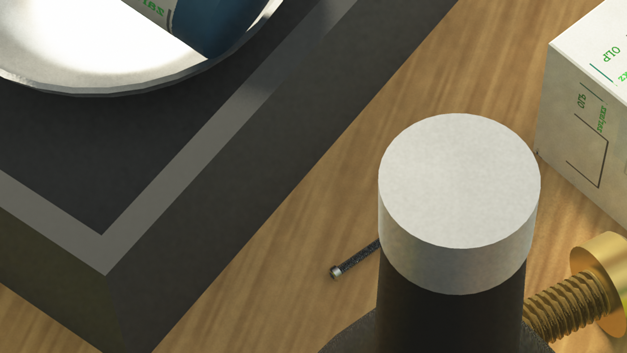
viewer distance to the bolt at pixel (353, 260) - 62.7 centimetres
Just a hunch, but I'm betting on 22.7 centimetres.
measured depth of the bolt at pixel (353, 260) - 62.7 centimetres
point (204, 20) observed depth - 59.3 centimetres
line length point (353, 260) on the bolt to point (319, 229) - 2.3 centimetres
